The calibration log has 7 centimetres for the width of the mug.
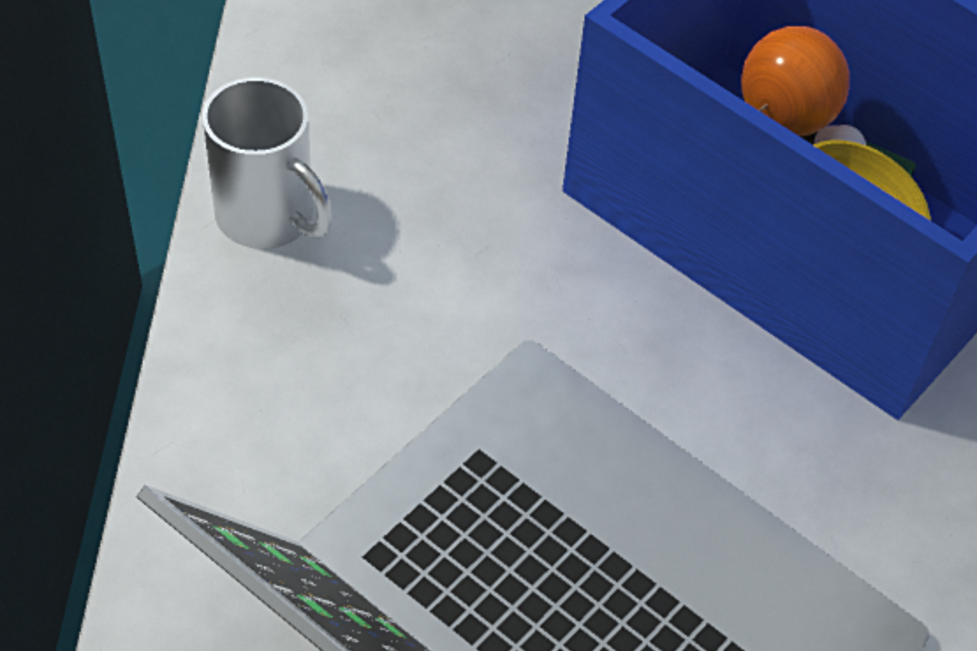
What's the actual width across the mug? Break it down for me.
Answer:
Real size = 7.0 cm (given)
So the width is 7.0 cm.
